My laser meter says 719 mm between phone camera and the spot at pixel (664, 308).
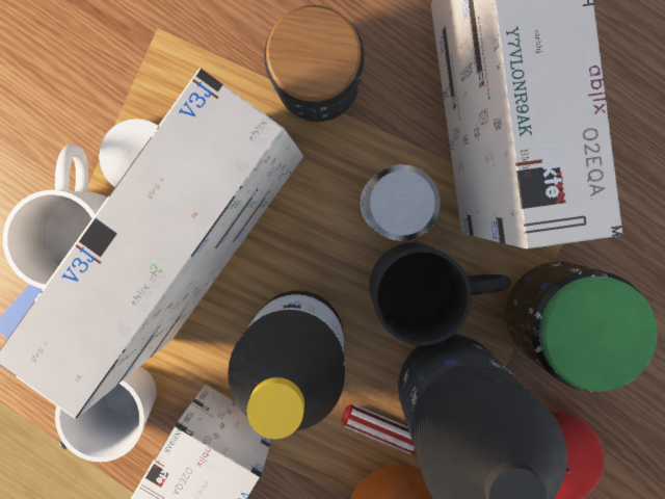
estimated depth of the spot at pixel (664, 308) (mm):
719
